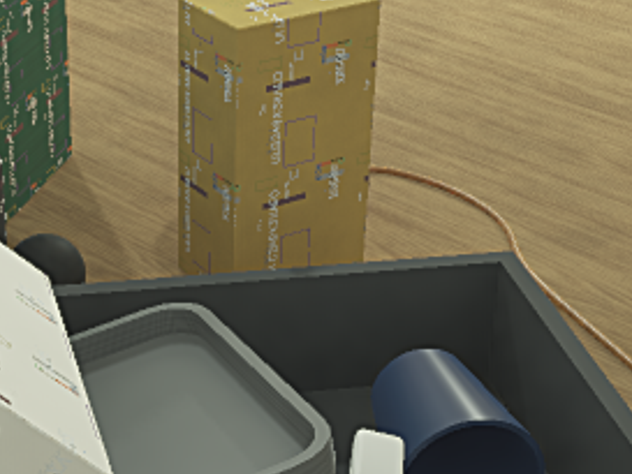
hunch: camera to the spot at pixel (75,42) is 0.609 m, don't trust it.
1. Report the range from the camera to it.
1.283 m
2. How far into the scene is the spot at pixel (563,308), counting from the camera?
0.908 m
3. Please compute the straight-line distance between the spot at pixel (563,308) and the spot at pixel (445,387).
0.224 m
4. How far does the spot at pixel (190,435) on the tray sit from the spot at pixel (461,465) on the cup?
0.156 m
